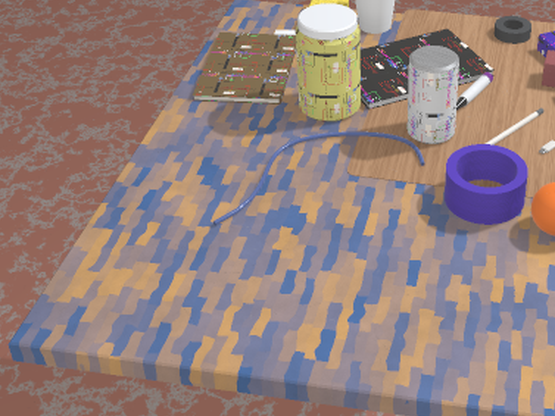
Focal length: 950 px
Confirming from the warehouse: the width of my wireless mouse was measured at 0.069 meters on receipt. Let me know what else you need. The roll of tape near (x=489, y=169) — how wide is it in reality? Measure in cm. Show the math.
Depth ≈ 114.8 cm
Edge pixels: (445, 181), (525, 187)
Apparent size = √((525 - 445)² + (187 - 181)²) = 80 px
Real size = depth × apparent size / focal length = 114.8 × 80 / 950 = 9.7 cm
